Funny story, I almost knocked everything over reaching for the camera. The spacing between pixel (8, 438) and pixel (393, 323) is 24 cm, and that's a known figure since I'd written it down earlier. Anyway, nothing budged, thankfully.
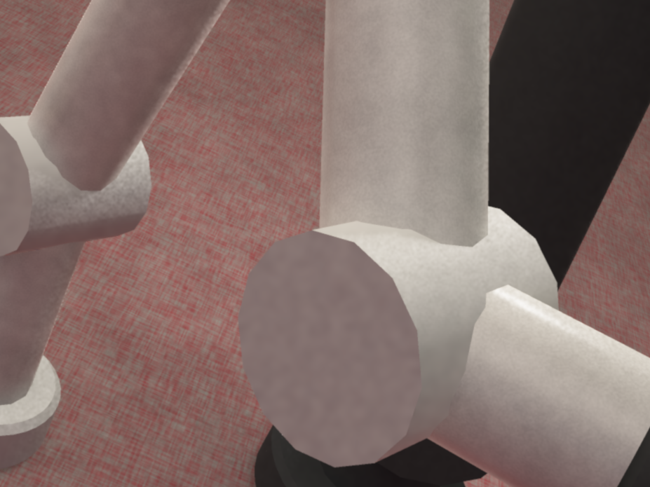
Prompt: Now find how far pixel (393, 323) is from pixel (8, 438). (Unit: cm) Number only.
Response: 24

